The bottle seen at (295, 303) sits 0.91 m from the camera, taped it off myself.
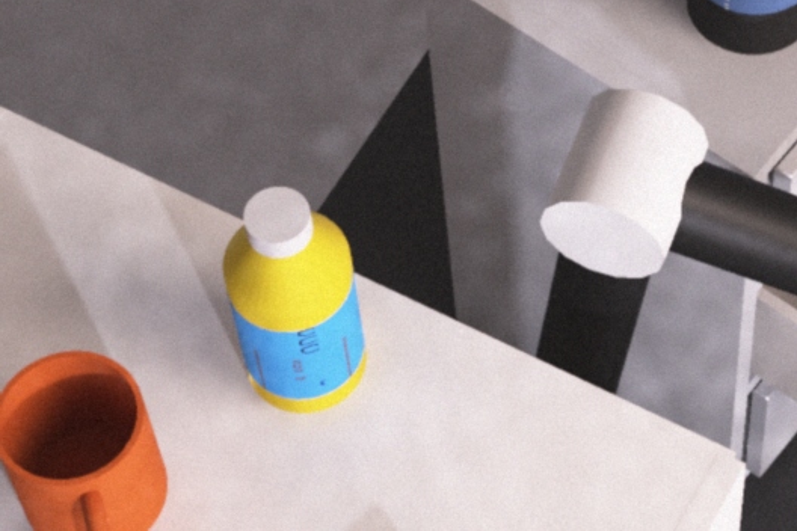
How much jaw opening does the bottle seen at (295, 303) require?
0.04 m
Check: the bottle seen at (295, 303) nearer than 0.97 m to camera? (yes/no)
yes
